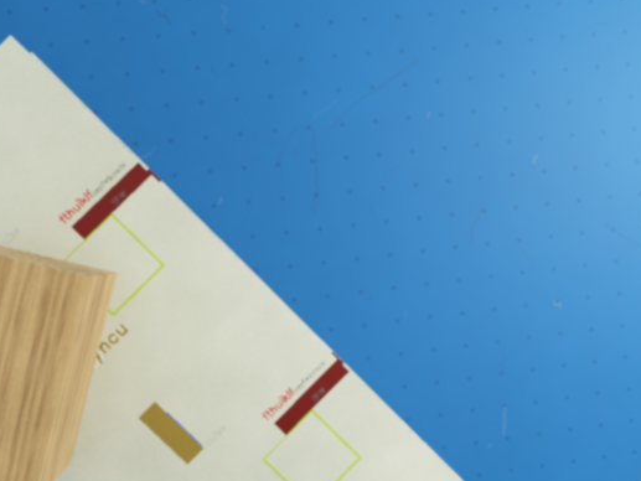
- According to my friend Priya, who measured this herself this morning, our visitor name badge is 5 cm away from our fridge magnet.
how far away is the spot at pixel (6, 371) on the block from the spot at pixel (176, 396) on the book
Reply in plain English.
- Around 5.6 cm, point to point.
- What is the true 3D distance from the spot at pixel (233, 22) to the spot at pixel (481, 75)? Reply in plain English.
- Approximately 9.2 cm.
